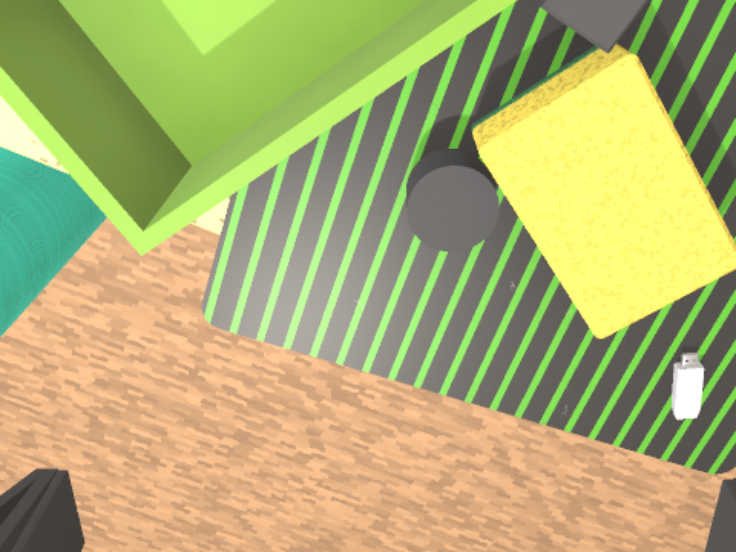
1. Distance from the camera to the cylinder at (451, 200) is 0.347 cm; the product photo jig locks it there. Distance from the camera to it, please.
Roughly 0.347 m. The 0.347 cm figure must have the wrong number or unit.
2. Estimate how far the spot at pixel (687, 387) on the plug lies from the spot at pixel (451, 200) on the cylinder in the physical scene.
0.172 m
